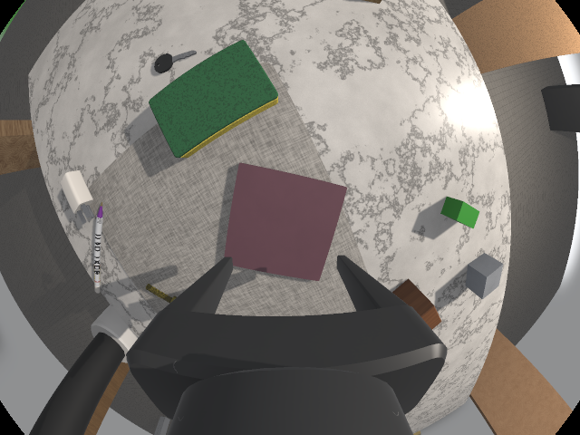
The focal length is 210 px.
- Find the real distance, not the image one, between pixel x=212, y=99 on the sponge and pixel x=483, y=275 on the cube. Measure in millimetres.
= 358
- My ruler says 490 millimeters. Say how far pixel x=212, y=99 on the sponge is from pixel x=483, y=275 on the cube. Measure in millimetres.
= 490
